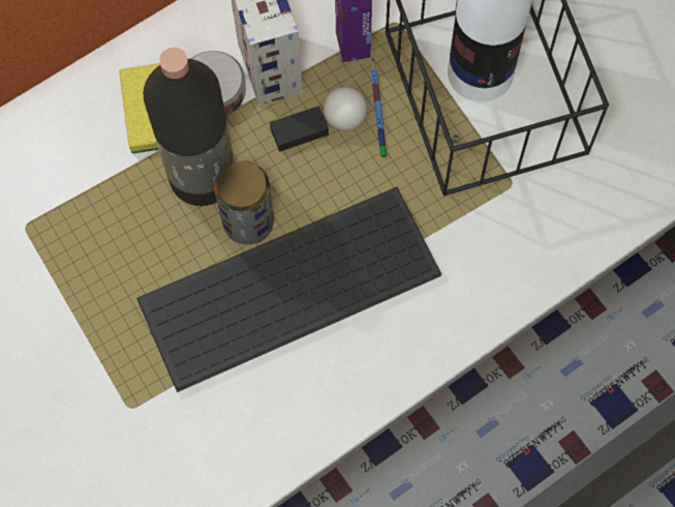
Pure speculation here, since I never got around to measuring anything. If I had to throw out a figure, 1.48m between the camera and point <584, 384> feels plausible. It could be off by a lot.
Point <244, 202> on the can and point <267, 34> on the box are 0.21m apart.
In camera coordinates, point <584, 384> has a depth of 2.42m.
